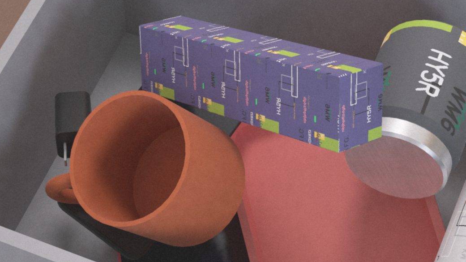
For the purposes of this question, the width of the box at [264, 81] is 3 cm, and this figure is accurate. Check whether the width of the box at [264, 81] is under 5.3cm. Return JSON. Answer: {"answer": true}
